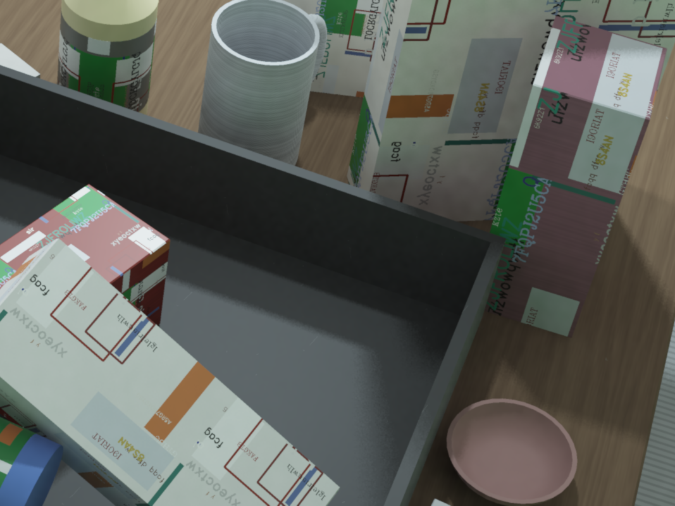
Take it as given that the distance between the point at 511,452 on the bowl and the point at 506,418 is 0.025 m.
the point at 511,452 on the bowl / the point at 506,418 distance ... 0.025 m
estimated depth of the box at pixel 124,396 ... 1.064 m
